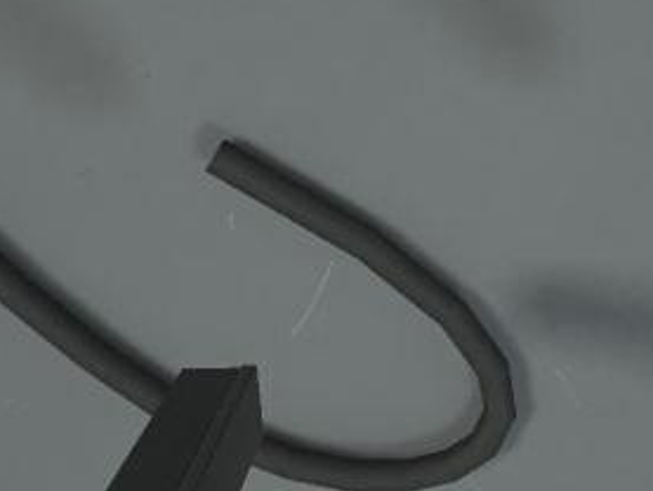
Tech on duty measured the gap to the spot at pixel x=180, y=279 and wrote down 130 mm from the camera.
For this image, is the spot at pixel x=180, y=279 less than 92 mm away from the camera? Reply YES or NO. NO
